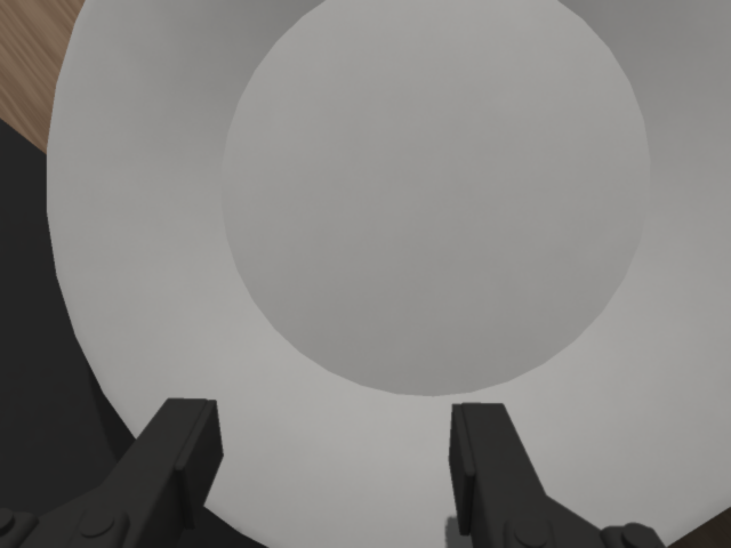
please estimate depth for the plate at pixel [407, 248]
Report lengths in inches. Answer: about 5.5 in
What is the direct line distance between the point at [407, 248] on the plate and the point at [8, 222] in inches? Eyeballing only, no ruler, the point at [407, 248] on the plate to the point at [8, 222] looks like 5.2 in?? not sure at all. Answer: about 5 in
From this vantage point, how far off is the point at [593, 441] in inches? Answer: about 4.9 in
